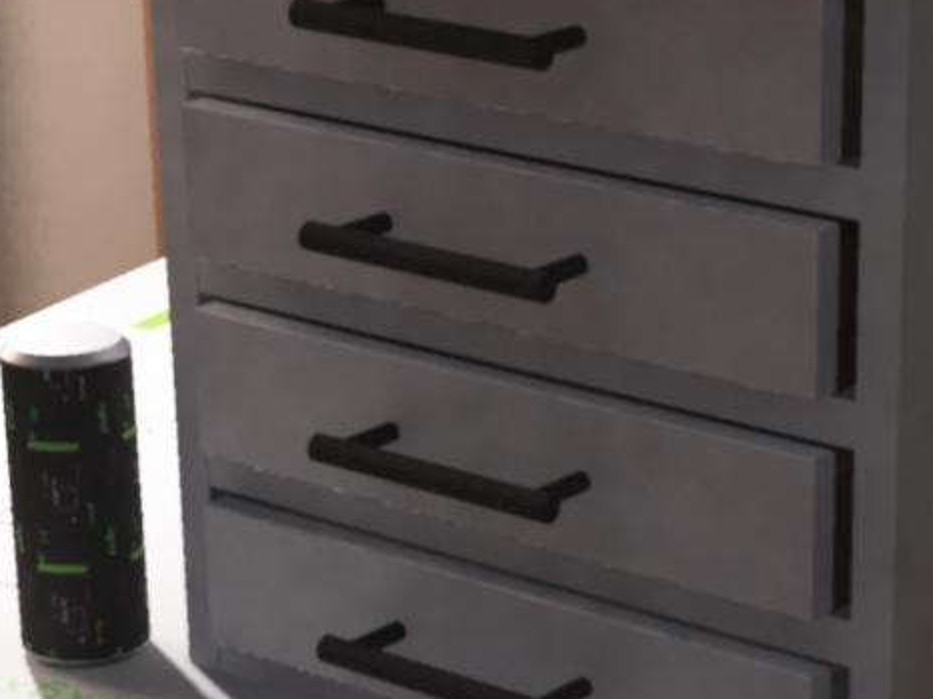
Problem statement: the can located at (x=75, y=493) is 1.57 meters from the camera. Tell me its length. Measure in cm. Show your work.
Distance = 157.0 cm (your figure)
Endpoints: (63, 321), (85, 667)
Apparent size = √((85 − 63)² + (667 − 321)²) = 347 px
Focal length ≈ 3320 px
Physical size = distance × apparent size / focal length = 157.0 × 347 / 3320 = 16.4 cm
